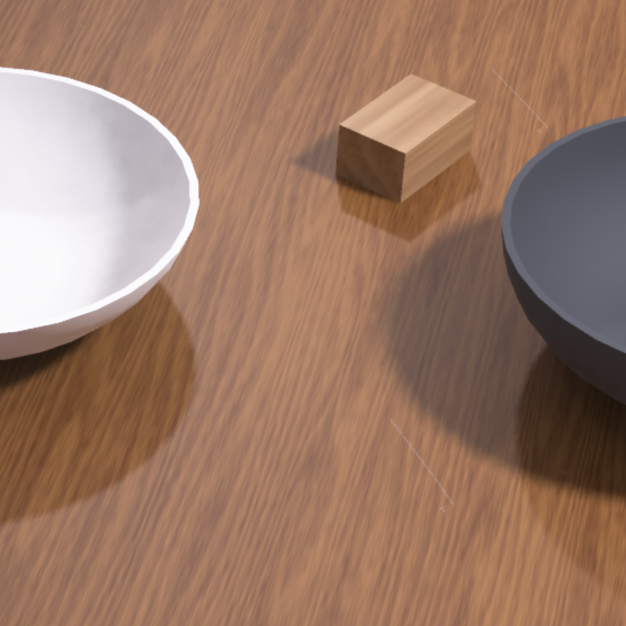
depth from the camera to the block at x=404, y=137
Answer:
The block at x=404, y=137 sits about 0.946m away.
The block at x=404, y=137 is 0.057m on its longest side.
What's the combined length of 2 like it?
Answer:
It works out to 0.114m.
